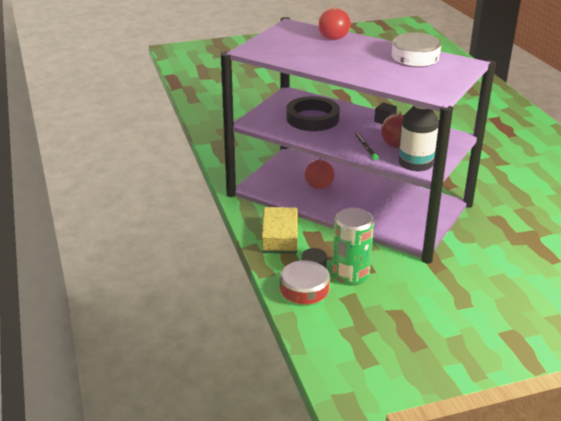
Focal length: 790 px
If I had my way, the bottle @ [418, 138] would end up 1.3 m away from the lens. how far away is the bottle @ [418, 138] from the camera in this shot Roughly 1.35 m
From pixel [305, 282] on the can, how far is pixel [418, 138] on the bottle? Roughly 0.31 m
